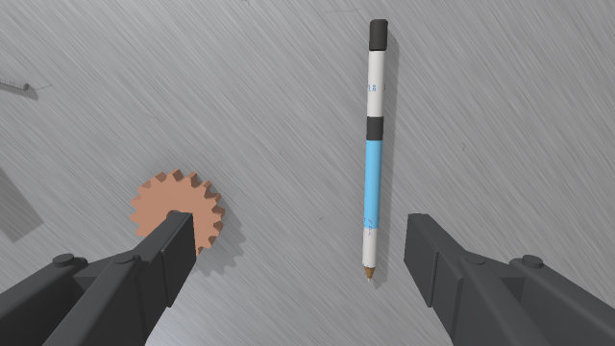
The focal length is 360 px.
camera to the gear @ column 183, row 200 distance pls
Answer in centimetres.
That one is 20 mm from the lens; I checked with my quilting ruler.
It looks closer to 19.9 centimeters, so I'd double-check that 20 mm.
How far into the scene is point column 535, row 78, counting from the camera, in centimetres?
18.7 centimeters
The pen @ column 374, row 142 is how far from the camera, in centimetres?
18.9 centimeters
